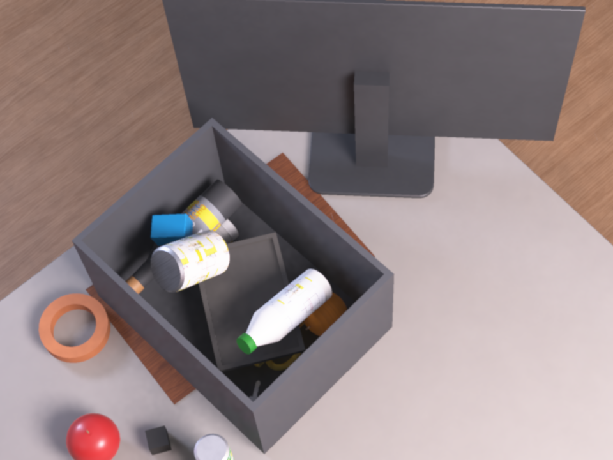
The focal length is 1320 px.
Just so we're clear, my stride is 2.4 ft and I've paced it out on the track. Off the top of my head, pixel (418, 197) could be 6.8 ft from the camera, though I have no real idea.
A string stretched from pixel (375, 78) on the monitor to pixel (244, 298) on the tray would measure 1.3 ft.
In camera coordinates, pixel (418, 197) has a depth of 7.5 ft.
